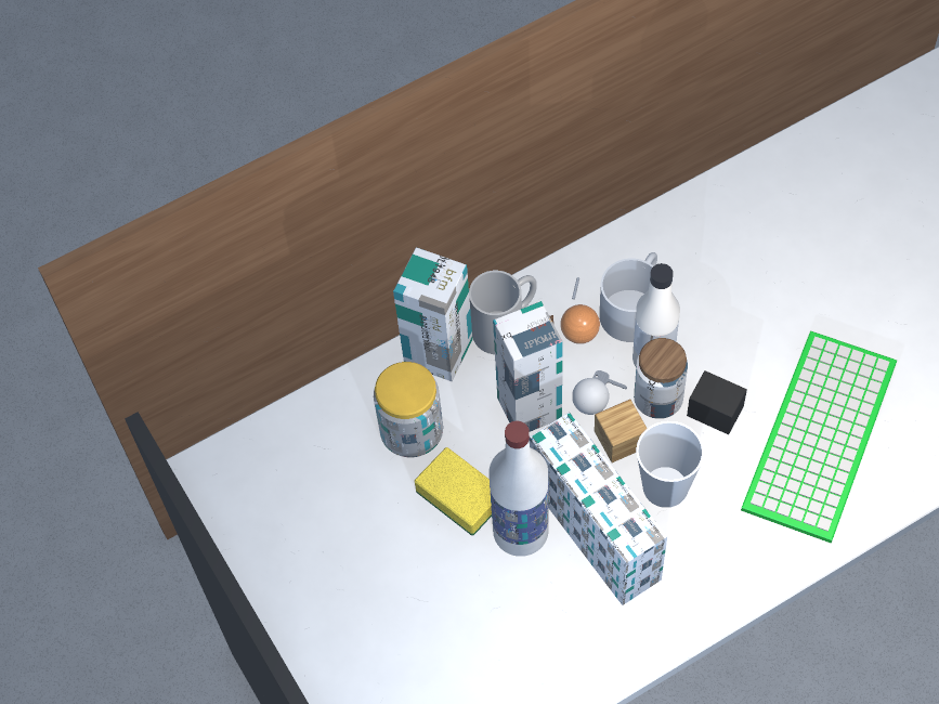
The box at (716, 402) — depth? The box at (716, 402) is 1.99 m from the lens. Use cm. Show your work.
Depth ≈ 199.0 cm (your figure)
There's nothing to calculate: the depth is 199.0 cm.
